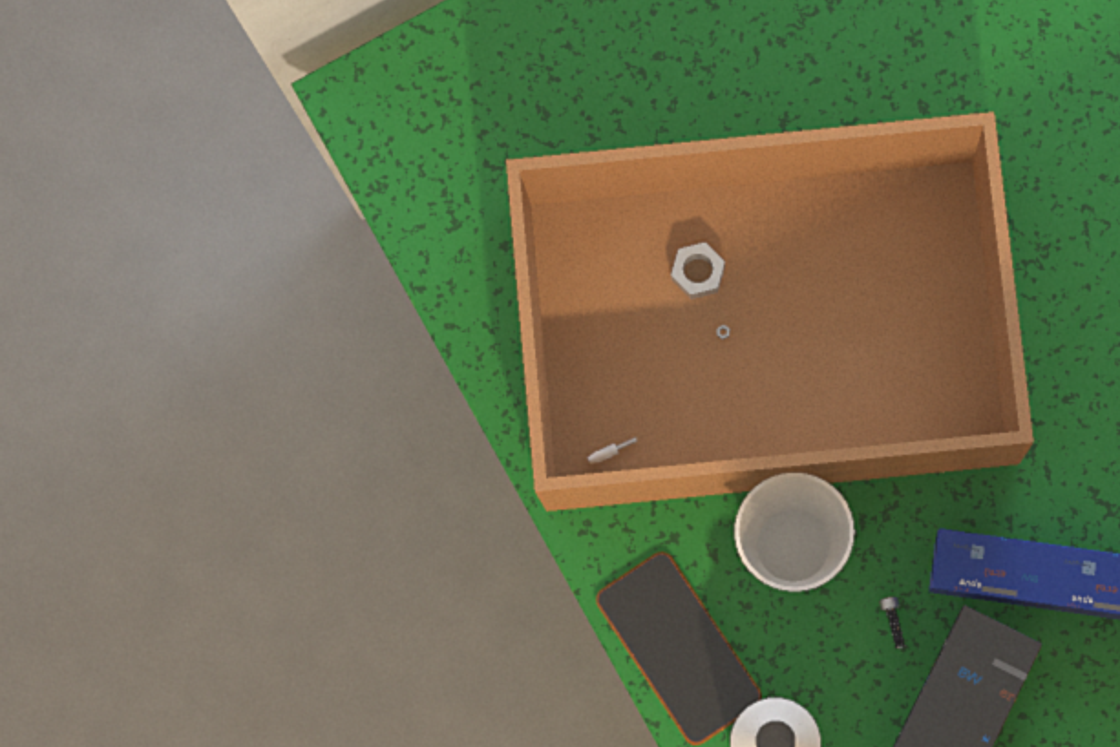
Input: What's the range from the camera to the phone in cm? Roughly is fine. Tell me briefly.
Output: Looks like 225 cm.
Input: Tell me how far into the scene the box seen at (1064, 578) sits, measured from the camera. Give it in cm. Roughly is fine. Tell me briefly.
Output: Maybe 223 cm.
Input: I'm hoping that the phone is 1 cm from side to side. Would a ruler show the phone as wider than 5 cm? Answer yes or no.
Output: yes
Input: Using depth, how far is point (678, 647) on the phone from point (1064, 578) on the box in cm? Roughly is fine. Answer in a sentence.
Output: It's about 31 cm.
